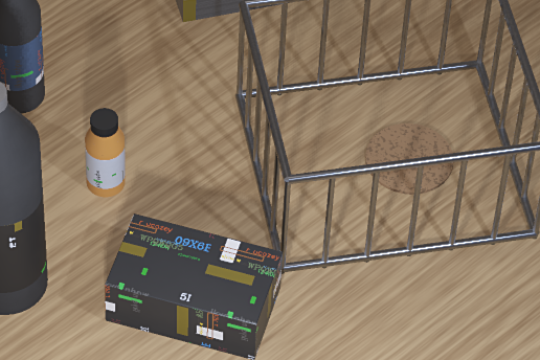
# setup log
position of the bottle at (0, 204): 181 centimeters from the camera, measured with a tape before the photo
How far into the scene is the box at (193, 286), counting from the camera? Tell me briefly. The depth is 188 centimeters.
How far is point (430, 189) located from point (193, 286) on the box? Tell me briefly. It comes to 24 centimeters.
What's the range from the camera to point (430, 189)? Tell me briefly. That's 201 centimeters.
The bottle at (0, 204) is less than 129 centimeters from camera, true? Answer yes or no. No.
